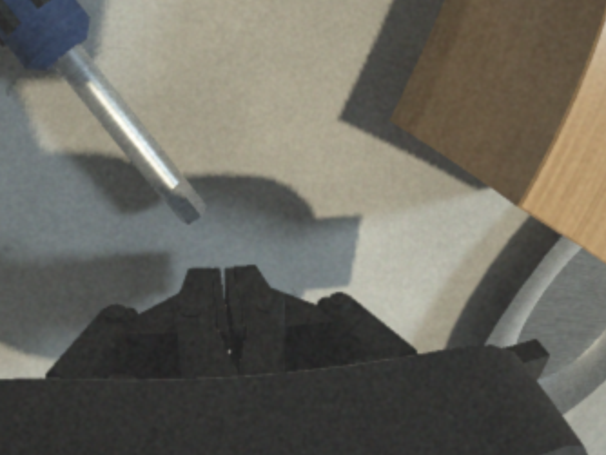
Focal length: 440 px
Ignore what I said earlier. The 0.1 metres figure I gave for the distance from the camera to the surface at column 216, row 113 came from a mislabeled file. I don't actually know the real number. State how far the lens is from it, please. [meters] 0.099
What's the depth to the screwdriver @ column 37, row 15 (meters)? 0.062
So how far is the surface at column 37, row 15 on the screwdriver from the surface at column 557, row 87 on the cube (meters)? 0.094
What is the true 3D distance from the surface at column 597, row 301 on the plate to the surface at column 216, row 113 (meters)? 0.201
